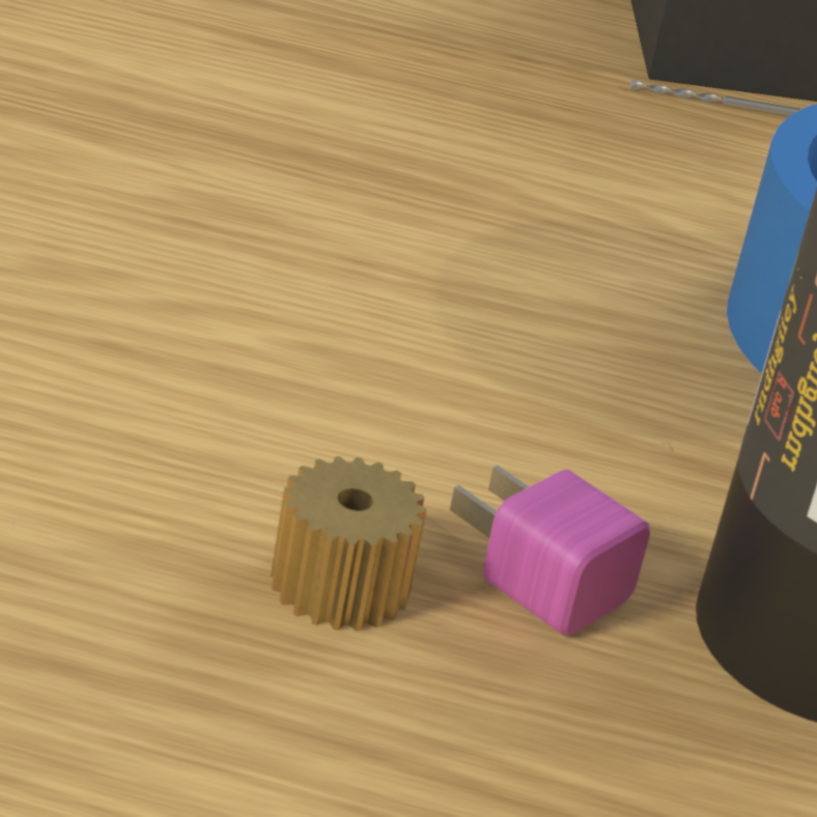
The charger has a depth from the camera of 480 mm.
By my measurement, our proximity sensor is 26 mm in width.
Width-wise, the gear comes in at 29 mm.
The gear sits 468 mm from the camera.
